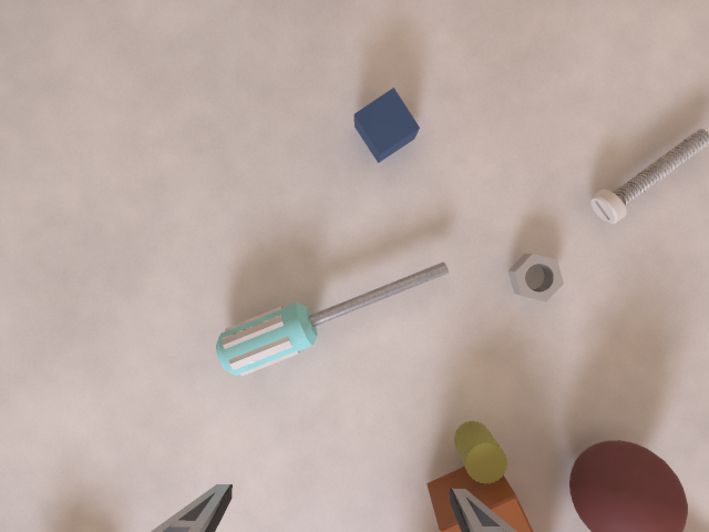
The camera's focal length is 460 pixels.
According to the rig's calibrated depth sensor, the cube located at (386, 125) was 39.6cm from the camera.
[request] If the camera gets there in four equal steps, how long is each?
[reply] 9.9cm
